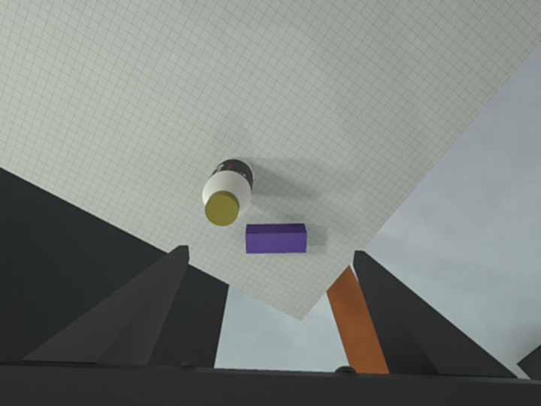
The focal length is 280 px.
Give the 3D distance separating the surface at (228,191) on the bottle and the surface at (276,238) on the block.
Roughly 12.7cm in a straight line.
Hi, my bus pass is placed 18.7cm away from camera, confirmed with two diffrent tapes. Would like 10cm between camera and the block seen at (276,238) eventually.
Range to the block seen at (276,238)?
Maybe 36.8cm.
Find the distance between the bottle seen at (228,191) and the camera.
Around 26.4cm.
